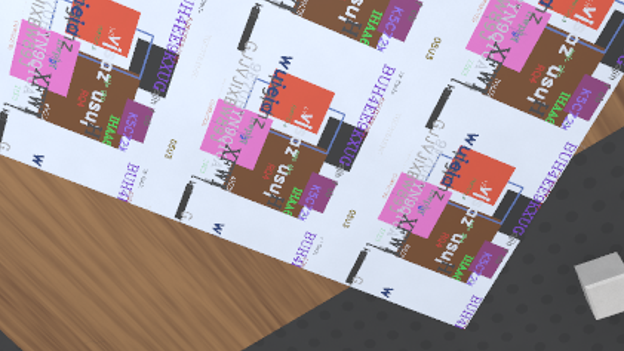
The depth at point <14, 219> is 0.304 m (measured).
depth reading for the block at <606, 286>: 0.283 m
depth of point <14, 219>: 0.304 m
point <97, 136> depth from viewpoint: 0.287 m
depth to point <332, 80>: 0.273 m
